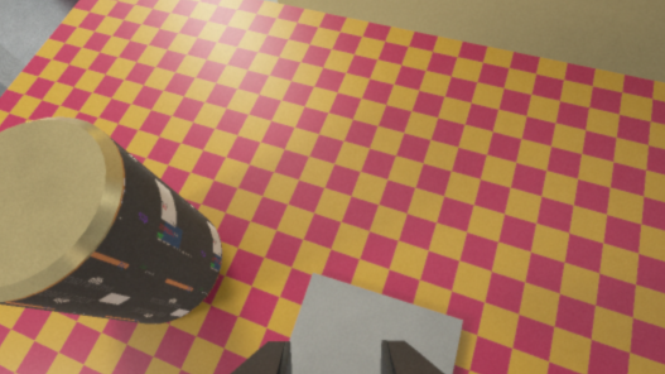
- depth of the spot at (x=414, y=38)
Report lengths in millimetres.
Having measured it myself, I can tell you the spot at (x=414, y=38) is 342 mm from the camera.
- 342 mm.
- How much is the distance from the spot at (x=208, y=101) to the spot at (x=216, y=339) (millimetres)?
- Roughly 199 mm.
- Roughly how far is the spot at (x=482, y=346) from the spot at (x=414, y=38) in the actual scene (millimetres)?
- Roughly 260 mm.
